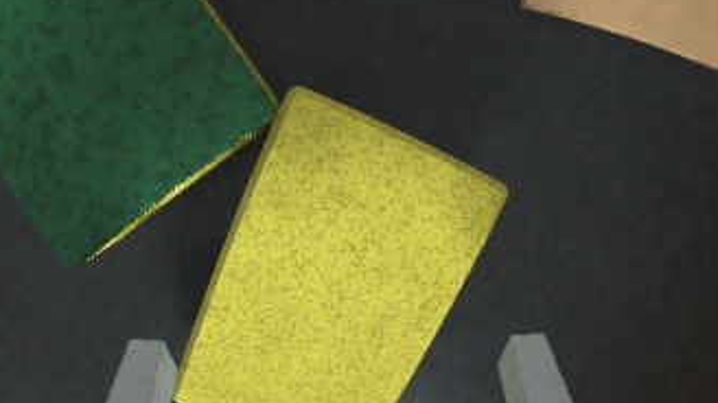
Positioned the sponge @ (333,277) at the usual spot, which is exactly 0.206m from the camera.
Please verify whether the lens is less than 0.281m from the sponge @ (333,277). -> yes
